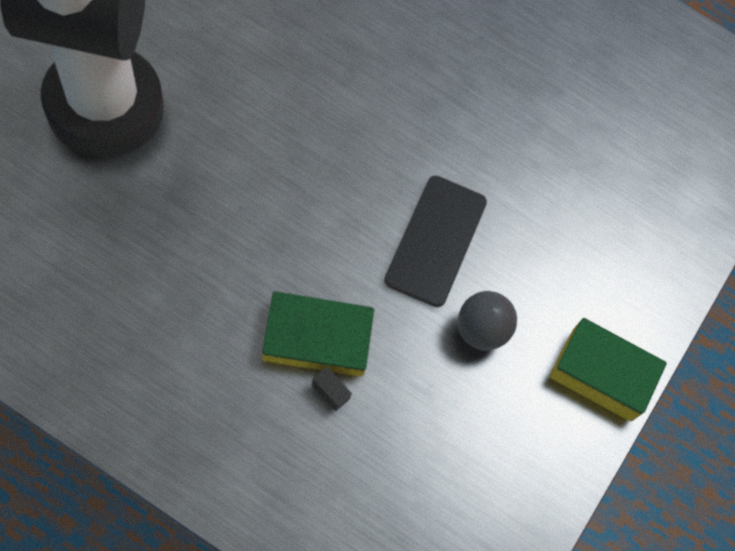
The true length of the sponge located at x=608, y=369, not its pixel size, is 4.4 inches.
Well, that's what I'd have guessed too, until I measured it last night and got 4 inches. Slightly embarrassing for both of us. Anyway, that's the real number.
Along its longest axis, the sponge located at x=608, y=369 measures 4 inches.
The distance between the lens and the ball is 37.6 inches.
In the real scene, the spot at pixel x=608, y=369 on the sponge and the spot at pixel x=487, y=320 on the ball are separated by 5.4 inches, point to point.
